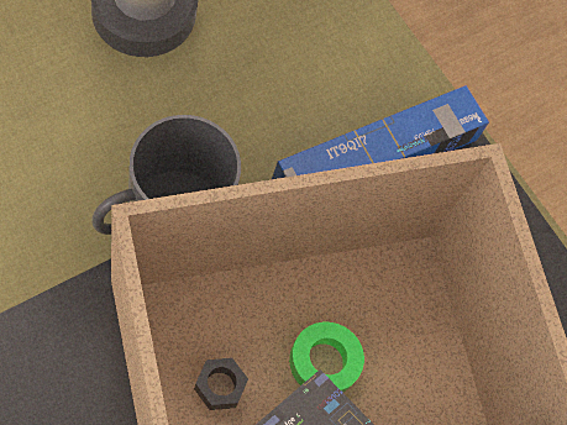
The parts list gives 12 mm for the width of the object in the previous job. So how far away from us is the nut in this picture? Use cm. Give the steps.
True size ≈ 3.8 cm
Edges: (199, 374), (241, 392)
Size in the image = √((241 - 199)² + (392 - 374)²) = 46 px
Focal length ≈ 1090 px
Distance = focal length · true size / size in the image = 1090 · 3.8 / 46 = 90.0 cm
